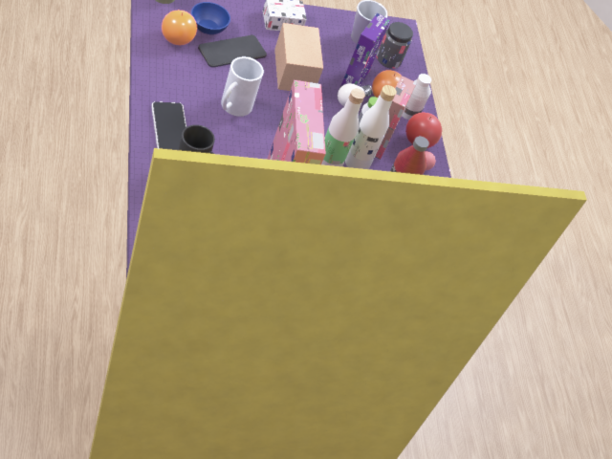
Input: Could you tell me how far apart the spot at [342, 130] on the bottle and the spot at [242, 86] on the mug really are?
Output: approx. 0.8 ft
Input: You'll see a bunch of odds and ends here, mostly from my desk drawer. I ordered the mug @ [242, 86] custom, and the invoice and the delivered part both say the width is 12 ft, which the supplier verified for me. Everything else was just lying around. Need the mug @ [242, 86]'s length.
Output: approx. 0.4 ft
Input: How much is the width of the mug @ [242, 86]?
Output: It looks closer to 0.2 ft, so I'd double-check that 12 ft.
